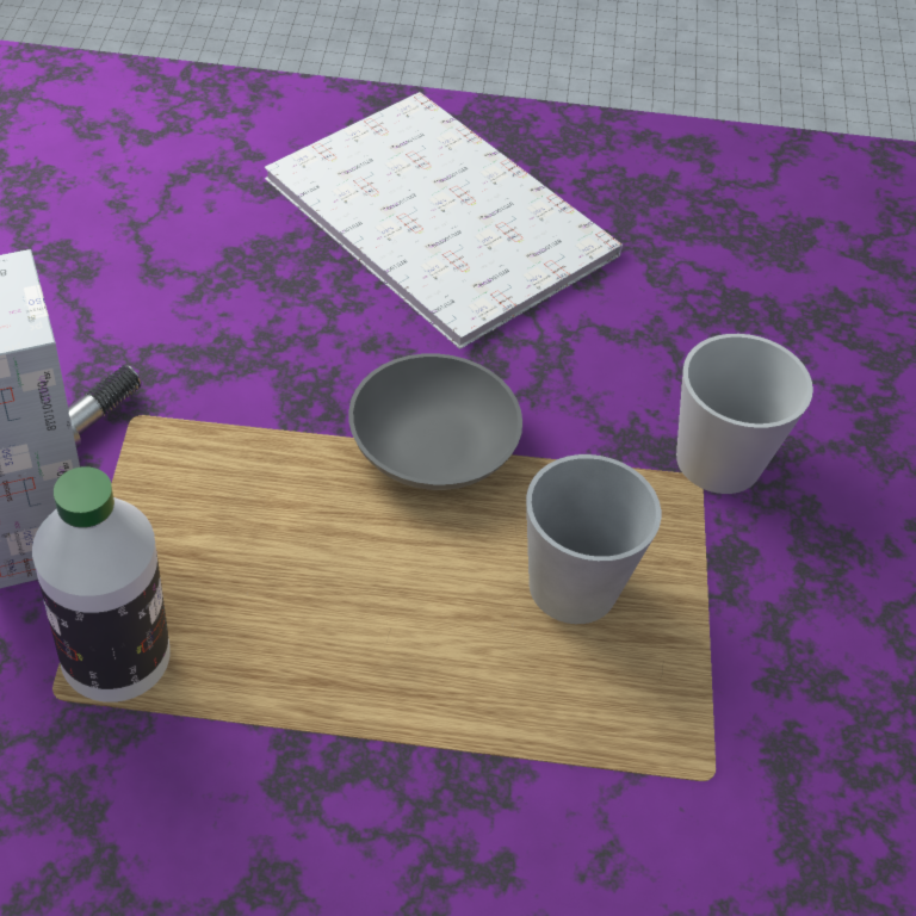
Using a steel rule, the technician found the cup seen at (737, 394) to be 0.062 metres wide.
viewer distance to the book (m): 0.887
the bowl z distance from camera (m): 0.788
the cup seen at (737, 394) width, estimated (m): 0.062
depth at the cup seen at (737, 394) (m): 0.766
